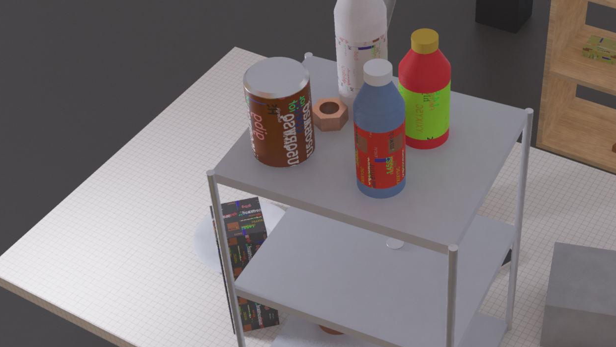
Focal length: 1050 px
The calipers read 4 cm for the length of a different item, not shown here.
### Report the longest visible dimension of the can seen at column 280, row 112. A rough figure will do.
13 cm.

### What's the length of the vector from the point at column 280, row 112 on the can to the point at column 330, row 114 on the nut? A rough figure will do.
11 cm.

